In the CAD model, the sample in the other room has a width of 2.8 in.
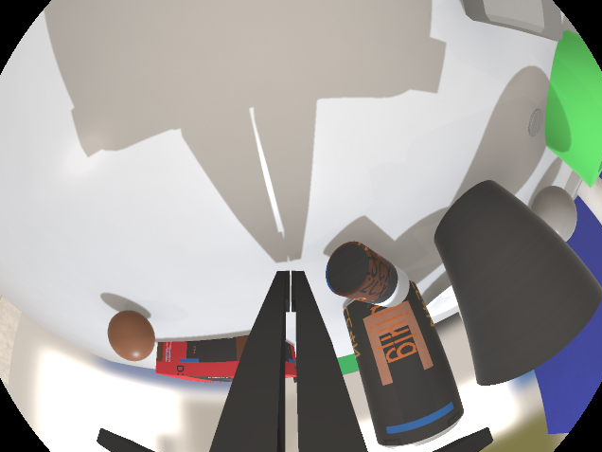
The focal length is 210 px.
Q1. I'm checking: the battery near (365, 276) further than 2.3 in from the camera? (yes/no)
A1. Yes.

